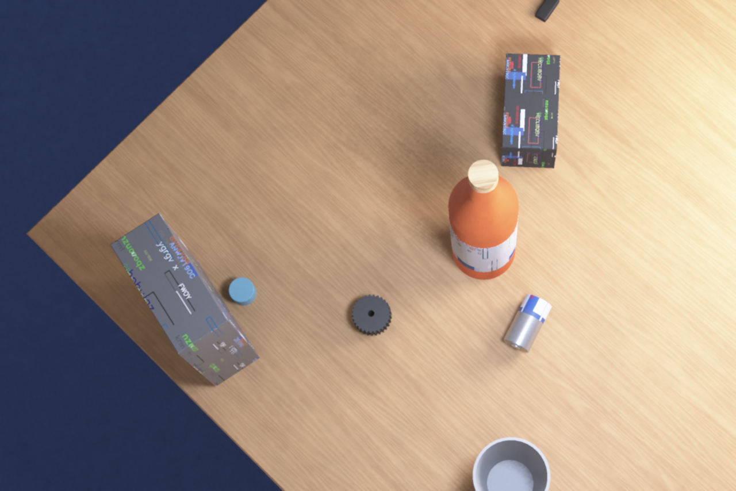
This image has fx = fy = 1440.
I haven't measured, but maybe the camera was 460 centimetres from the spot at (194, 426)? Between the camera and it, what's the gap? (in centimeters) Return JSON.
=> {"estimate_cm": 248}
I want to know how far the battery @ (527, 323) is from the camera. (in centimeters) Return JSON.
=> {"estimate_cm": 167}
